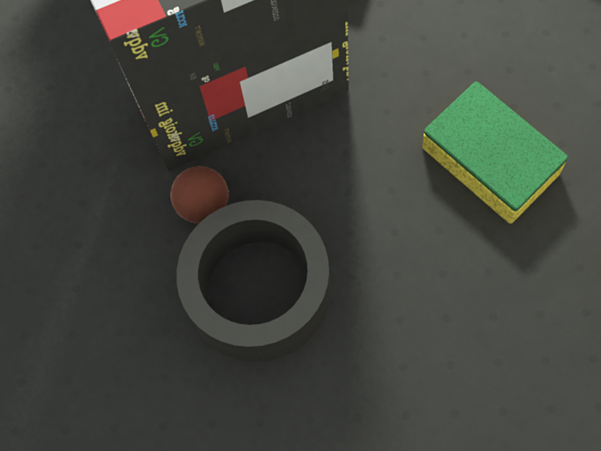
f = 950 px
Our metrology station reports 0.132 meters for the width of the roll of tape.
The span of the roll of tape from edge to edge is 0.132 meters.
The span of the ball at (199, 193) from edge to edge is 0.052 meters.
